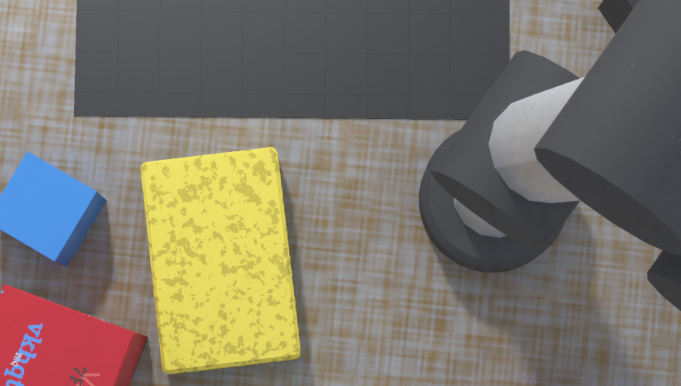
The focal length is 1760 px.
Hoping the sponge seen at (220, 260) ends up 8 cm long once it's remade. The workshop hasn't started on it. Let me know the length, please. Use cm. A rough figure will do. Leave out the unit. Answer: 11
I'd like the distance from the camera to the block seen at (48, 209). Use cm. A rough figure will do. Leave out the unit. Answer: 93
